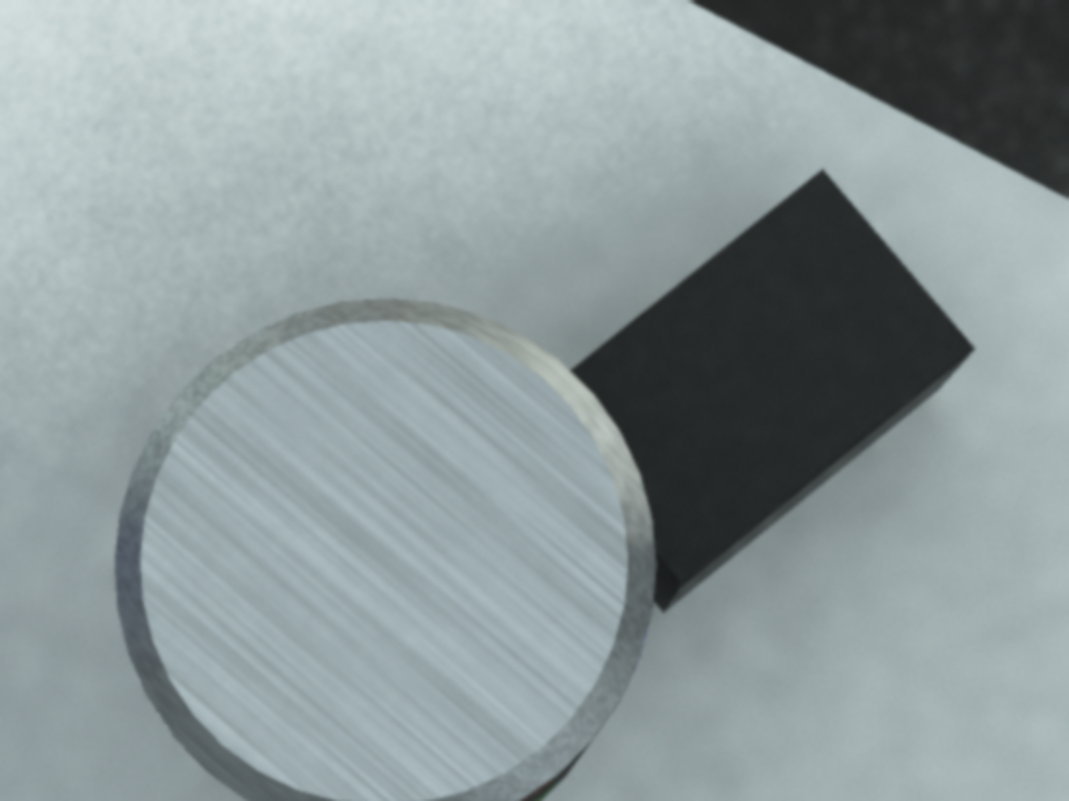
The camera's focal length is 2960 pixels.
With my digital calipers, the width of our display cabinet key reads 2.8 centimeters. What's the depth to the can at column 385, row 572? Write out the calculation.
True span ≈ 7.4 cm
Endpoints: (166, 411), (604, 724)
Apparent span = √((604 - 166)² + (724 - 411)²) = 538 px
Distance = focal length · true span / apparent span = 2960 · 7.4 / 538 = 40.7 cm
